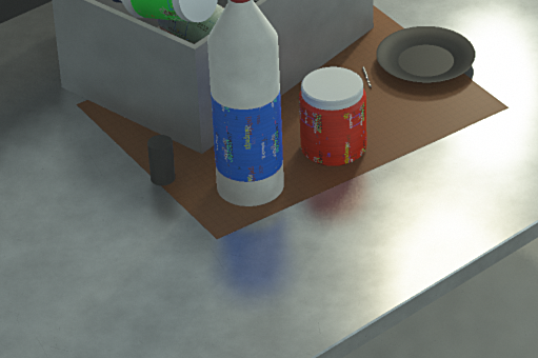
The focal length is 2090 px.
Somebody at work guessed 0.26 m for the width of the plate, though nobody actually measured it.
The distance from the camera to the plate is 3 m.
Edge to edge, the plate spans 0.14 m.
